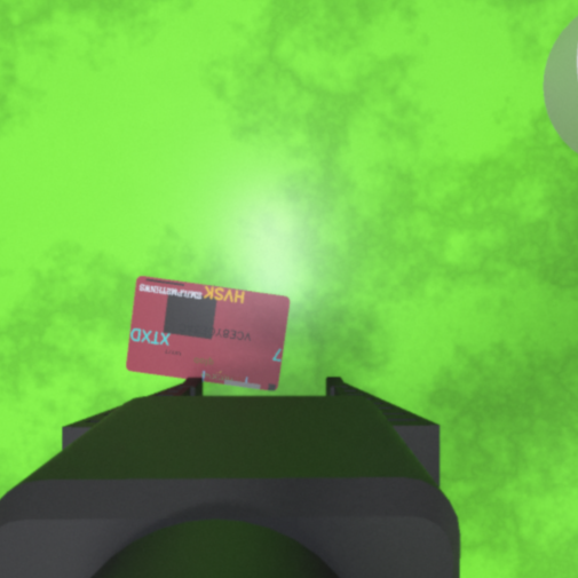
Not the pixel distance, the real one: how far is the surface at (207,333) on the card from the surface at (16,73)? 17.5 cm
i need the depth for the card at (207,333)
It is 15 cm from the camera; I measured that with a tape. 15 cm
